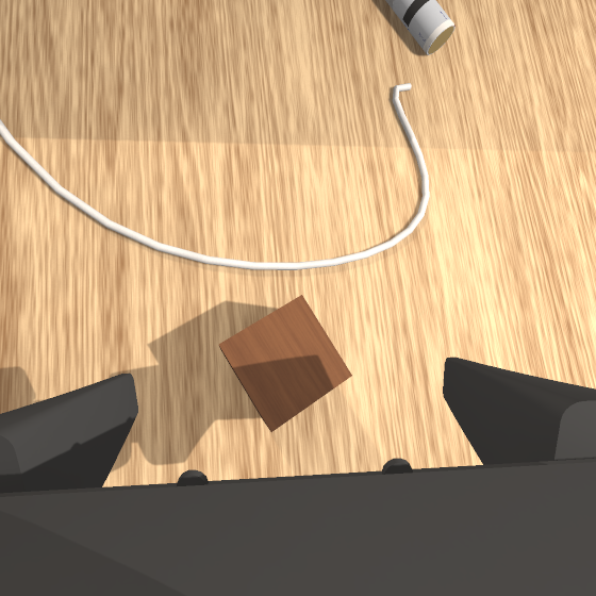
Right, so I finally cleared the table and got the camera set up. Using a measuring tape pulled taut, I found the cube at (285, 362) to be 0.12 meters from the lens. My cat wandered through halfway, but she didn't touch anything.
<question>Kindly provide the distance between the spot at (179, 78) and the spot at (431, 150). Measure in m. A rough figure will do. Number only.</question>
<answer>0.13</answer>
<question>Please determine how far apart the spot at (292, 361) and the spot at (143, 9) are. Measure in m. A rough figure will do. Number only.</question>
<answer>0.19</answer>
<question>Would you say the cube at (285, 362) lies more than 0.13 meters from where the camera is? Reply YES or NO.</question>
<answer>NO.</answer>
